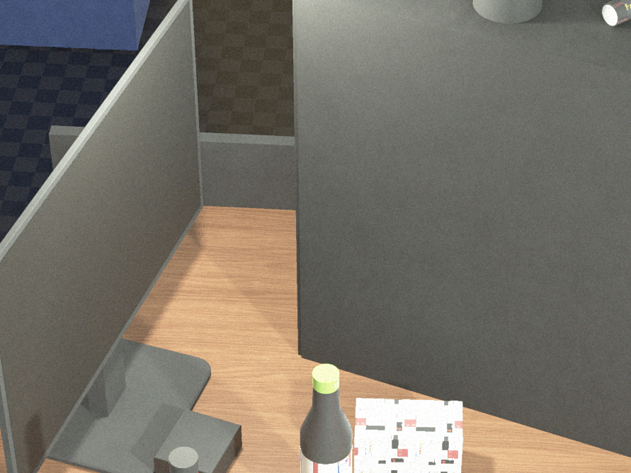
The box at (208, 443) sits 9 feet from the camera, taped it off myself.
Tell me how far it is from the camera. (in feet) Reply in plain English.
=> The camera depth at the box at (208, 443) is 9 feet.
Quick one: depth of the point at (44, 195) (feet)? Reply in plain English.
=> The distance between the lens and the point at (44, 195) is 7.9 feet.
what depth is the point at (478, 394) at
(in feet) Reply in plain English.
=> Seen from the camera, the point at (478, 394) lies at a depth of 9.3 feet.
